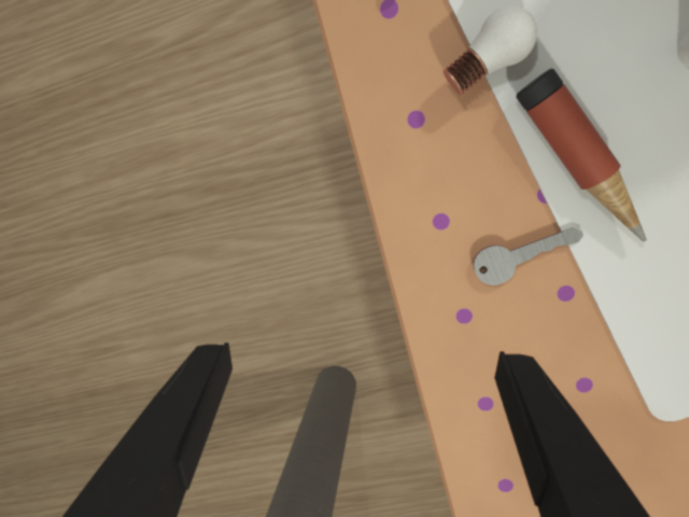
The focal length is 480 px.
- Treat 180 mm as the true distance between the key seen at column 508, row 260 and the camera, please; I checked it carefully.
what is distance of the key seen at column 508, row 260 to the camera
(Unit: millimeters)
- 180 mm
